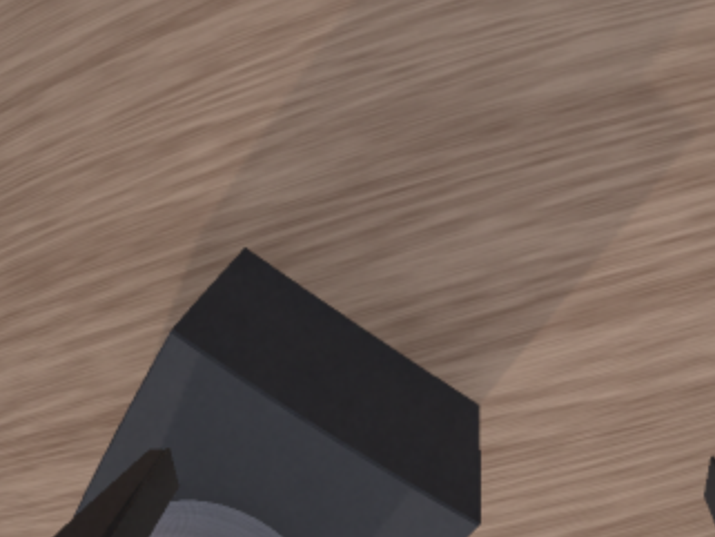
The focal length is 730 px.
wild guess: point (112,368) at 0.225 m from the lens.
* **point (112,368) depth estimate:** 0.273 m
